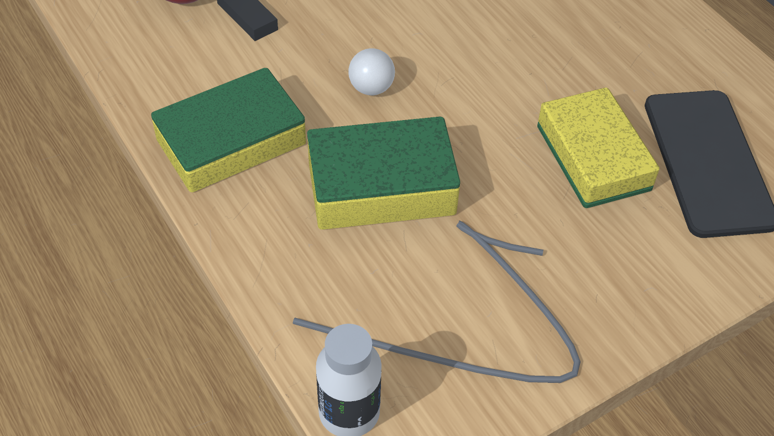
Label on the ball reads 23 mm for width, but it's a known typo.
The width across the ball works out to 38 mm.
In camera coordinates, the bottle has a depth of 686 mm.
